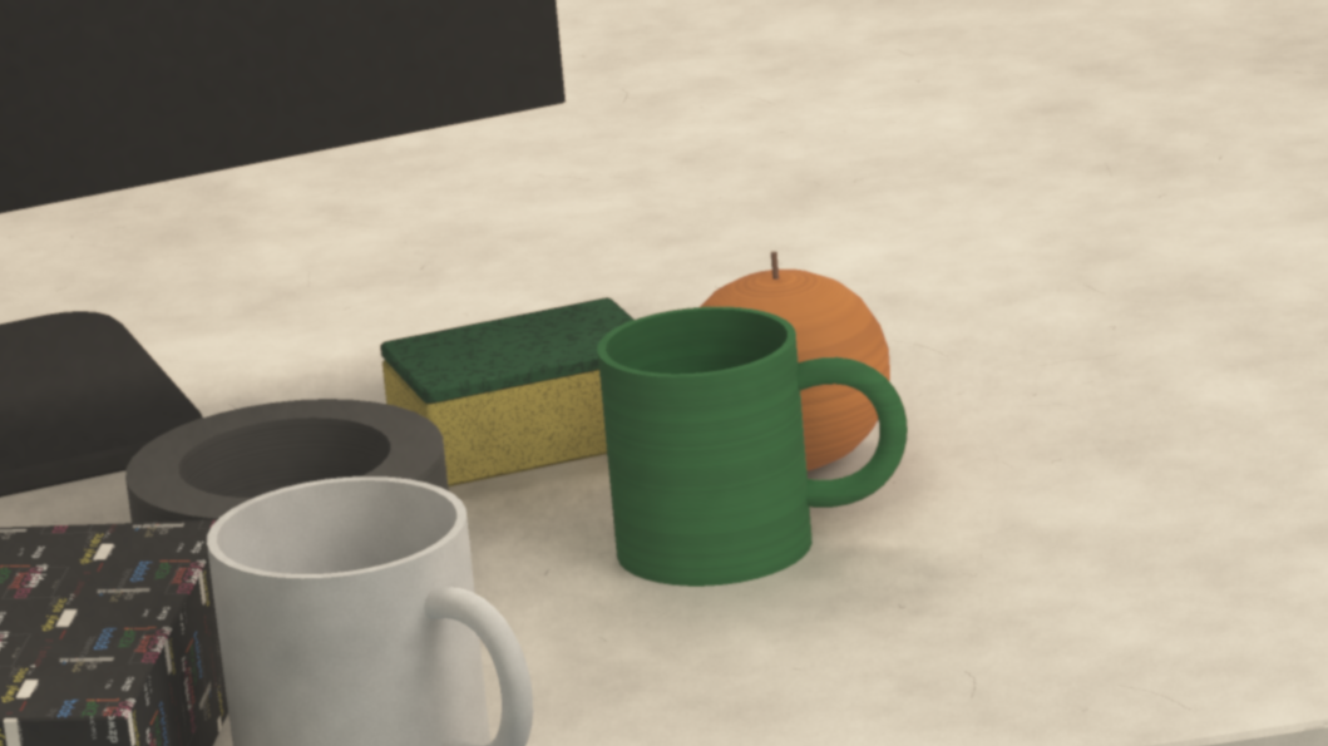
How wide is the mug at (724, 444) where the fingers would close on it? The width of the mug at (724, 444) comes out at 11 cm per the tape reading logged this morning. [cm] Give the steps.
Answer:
Physical size = 11.0 cm (as stated)
No estimate is needed, so the answer is 11.0 cm.
